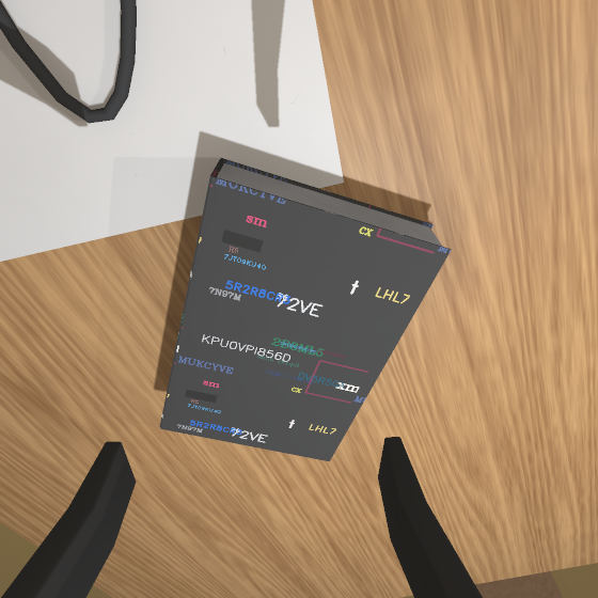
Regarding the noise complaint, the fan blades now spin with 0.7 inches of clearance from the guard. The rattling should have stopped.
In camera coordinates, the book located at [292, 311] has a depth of 9.2 inches.
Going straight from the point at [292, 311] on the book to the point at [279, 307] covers 0.3 inches.
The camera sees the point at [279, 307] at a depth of 9.2 inches.
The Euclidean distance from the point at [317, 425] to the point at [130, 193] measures 7.5 inches.
